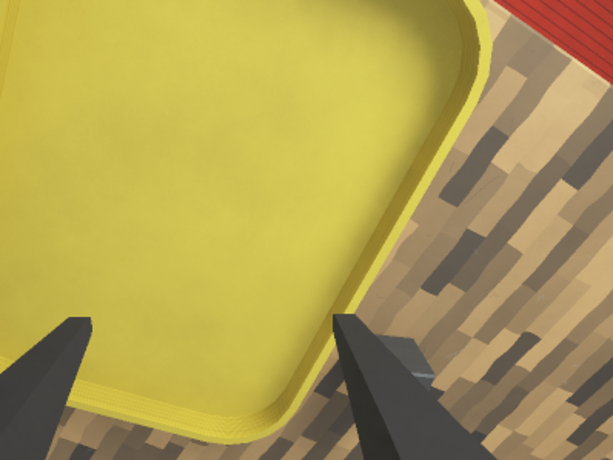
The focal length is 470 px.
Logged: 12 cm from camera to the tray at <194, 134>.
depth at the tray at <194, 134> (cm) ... 12
